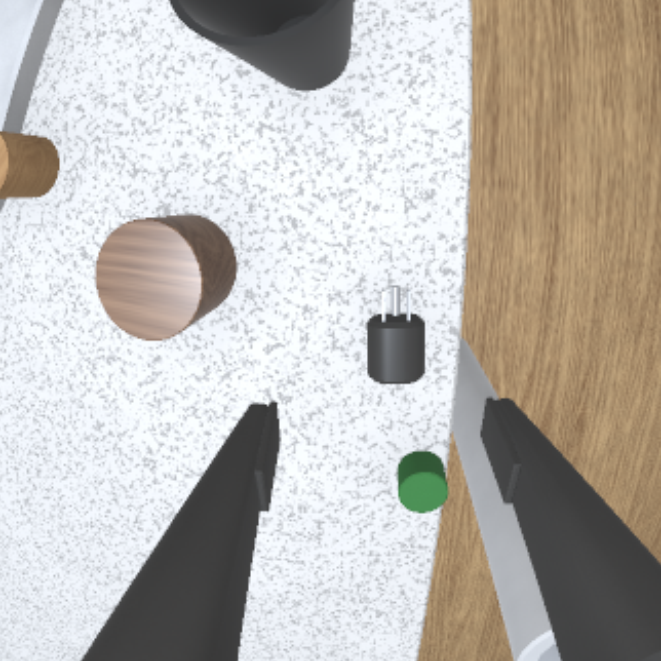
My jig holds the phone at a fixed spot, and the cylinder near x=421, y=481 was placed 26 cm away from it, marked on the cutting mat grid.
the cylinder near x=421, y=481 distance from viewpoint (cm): 26
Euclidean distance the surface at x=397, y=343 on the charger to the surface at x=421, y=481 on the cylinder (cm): 8
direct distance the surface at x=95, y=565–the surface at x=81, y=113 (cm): 34
